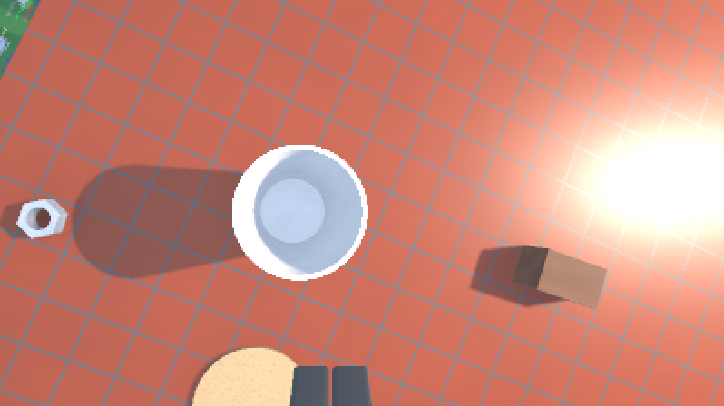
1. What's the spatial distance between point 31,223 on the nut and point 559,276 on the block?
Roughly 0.41 metres in a straight line.
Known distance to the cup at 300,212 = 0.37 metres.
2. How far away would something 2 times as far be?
That would be 0.74 metres.
